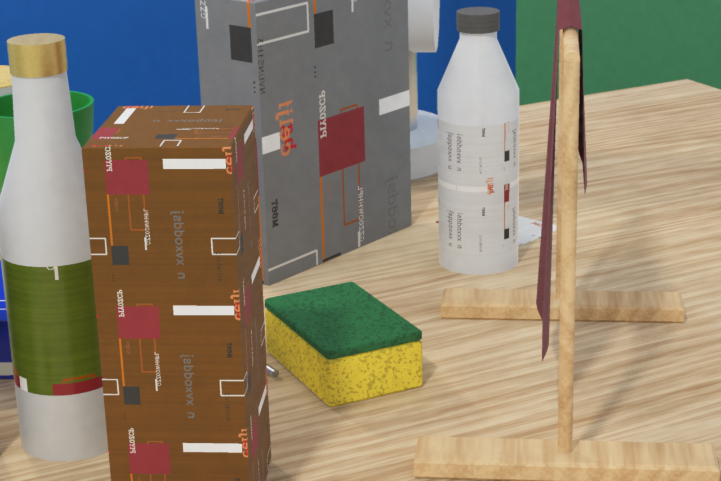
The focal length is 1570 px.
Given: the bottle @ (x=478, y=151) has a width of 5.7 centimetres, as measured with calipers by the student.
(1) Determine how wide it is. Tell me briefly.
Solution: 5.7 centimetres wide.
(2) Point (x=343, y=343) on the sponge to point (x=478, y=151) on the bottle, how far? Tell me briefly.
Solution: I get 23.2 centimetres.
